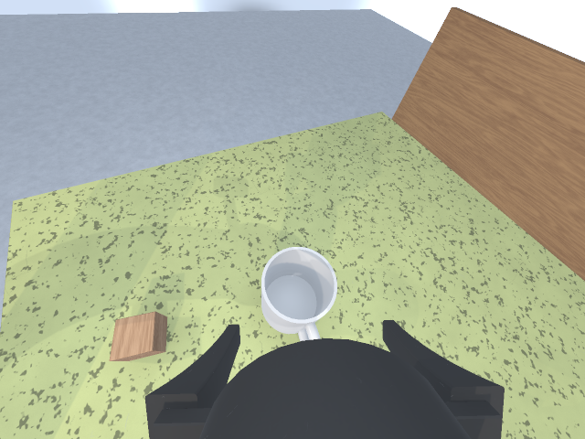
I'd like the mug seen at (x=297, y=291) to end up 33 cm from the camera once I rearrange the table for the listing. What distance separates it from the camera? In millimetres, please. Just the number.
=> 280
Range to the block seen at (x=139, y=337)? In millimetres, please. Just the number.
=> 208
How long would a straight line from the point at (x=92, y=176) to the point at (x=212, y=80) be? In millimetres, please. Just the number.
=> 1528
